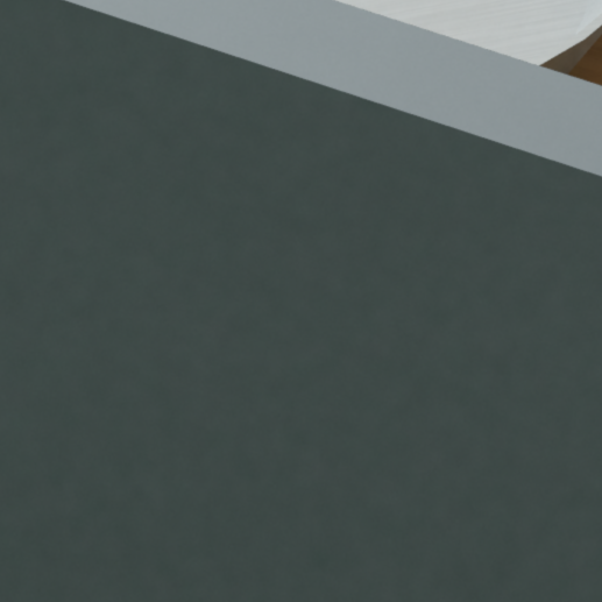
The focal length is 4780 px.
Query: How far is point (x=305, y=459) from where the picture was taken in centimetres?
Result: 83 cm
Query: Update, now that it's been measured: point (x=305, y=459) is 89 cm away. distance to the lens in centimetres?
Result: 89 cm
